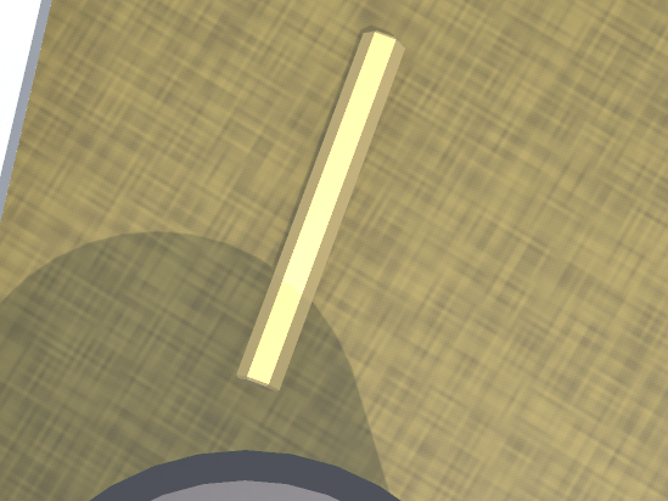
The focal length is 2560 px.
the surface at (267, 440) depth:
433 mm
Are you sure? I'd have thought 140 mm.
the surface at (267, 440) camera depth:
433 mm
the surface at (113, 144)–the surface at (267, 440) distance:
58 mm
